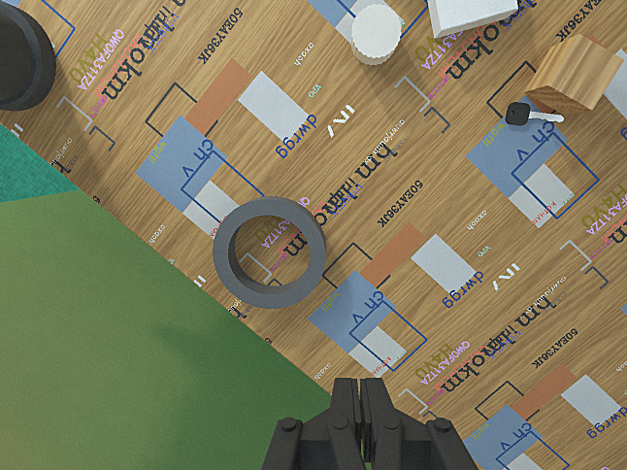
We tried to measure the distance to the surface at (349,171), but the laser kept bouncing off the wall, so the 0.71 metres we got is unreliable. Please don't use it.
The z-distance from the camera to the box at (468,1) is 0.305 metres.
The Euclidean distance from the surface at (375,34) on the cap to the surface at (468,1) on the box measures 0.077 metres.
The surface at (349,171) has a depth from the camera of 0.364 metres.
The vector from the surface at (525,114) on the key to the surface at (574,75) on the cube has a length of 0.049 metres.
